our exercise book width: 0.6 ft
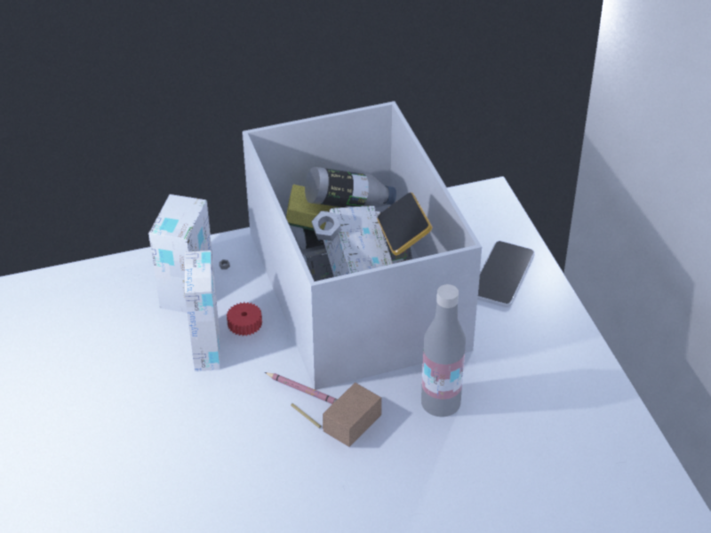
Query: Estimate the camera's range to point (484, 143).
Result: 12.7 ft
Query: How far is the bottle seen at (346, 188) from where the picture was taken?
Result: 6.9 ft
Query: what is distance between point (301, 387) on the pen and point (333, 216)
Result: 0.9 ft
